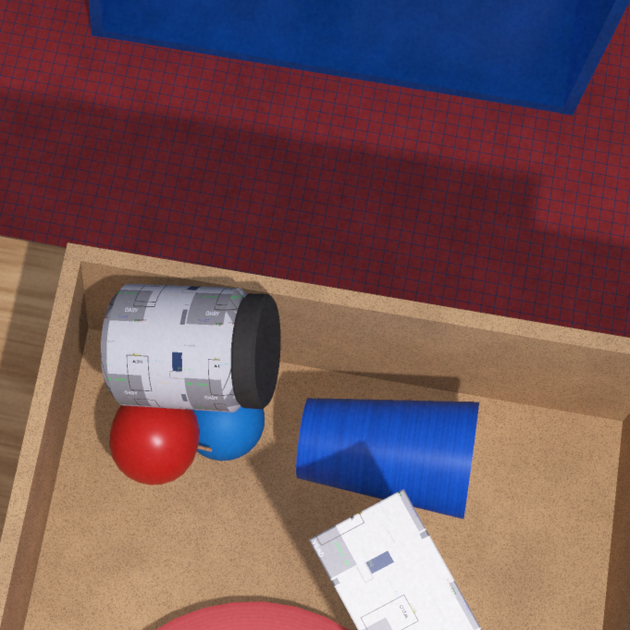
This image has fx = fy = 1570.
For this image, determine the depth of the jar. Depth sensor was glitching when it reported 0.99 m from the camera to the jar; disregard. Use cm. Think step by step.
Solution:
Physical size ≈ 7.5 cm
Endpoints: (187, 409), (193, 286)
Size in pixels = sqrt((193 - 187)^2 + (409 - 286)^2) = 123 px
Distance from the camera = focal length * physical size / size in pixels = 1570 * 7.5 / 123 = 95.7 cm
